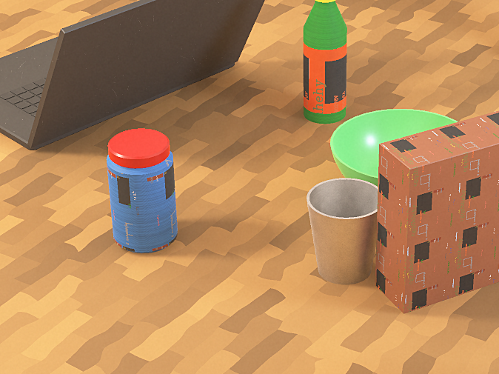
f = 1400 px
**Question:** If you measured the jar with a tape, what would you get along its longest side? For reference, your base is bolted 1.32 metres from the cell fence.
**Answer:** It's 0.14 metres long.

